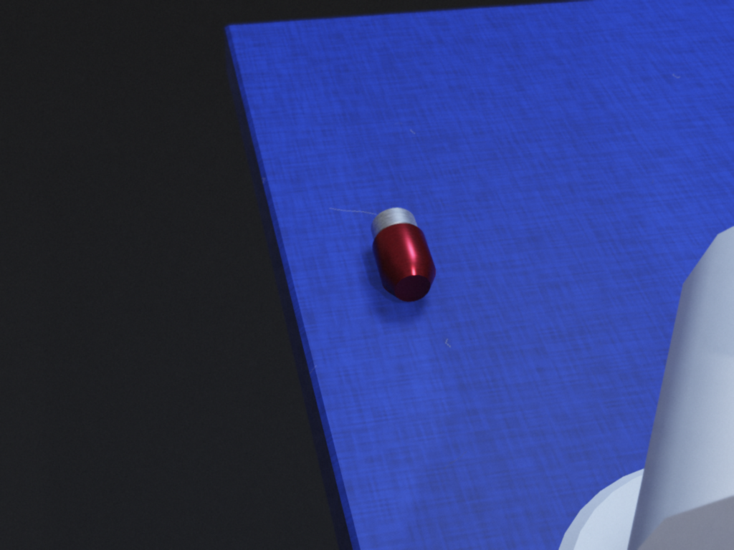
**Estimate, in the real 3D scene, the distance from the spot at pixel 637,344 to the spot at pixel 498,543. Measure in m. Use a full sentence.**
The Euclidean distance from the spot at pixel 637,344 to the spot at pixel 498,543 measures 0.108 m.

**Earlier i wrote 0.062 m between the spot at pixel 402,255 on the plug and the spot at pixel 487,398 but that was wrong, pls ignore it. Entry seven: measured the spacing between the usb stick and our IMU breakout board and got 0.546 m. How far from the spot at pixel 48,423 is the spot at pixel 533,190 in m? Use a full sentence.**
Going straight from the spot at pixel 533,190 to the spot at pixel 48,423 covers 1.072 m.

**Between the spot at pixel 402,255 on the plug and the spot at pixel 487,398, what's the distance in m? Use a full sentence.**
Measured in 3D, the distance from the spot at pixel 402,255 on the plug to the spot at pixel 487,398 is 0.063 m.

